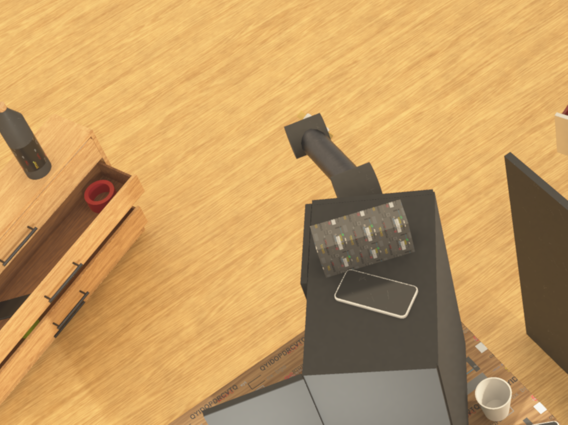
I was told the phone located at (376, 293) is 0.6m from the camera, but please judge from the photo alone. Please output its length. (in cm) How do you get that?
Distance ≈ 226.6 cm
Endpoints: (340, 283), (412, 303)
Apparent size = √((412 - 340)² + (303 - 283)²) = 75 px
Focal length ≈ 1180 px
Real size = distance · apparent size / focal length = 226.6 · 75 / 1180 = 14.4 cm
